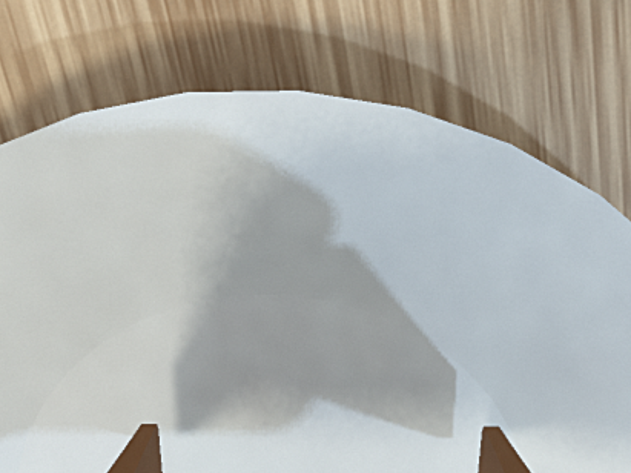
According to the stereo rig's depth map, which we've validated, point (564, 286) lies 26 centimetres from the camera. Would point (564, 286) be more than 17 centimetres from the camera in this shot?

yes

